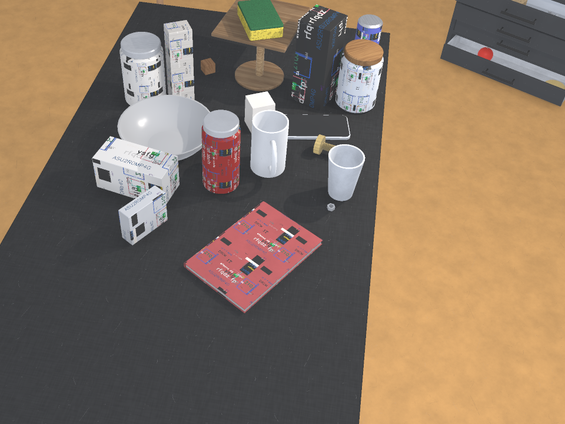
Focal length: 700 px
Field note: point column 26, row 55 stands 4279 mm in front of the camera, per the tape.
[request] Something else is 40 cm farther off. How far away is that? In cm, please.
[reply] 467.9 cm
